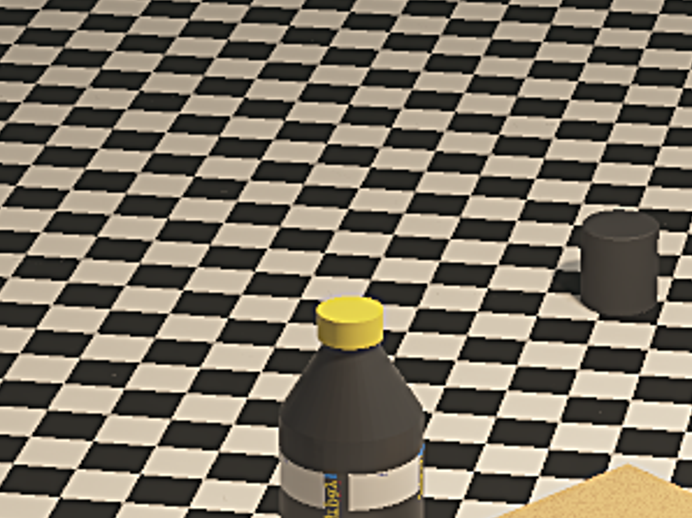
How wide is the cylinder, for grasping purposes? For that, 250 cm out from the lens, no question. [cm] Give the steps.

Depth ≈ 250.0 cm (given)
Endpoints: (581, 262), (658, 262)
Size in pixels = 658 - 581 = 77 px
Focal length ≈ 4400 px
Physical size = depth · size in pixels / focal length = 250.0 · 77 / 4400 = 4.4 cm
